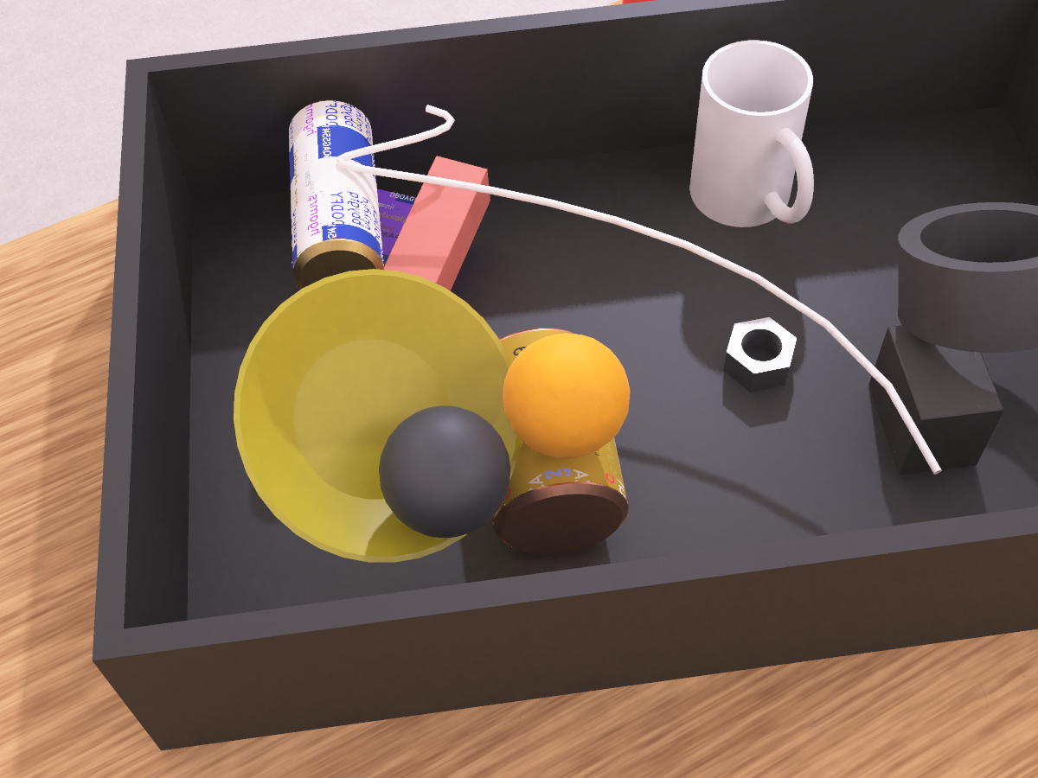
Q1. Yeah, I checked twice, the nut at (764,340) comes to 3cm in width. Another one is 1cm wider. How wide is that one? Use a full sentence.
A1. It works out to 4cm.

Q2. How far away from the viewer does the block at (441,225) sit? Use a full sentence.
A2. The range from the camera to the block at (441,225) is 63.4cm.

